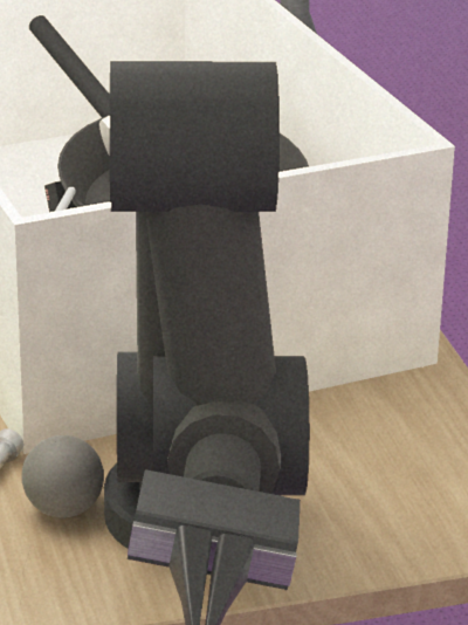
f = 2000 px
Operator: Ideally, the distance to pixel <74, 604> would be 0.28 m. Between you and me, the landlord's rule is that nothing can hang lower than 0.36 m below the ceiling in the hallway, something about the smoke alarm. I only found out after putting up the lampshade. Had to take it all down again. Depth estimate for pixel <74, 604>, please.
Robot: 1.53 m
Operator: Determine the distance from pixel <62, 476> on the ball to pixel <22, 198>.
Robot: 0.6 m
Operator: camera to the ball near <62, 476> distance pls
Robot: 1.59 m
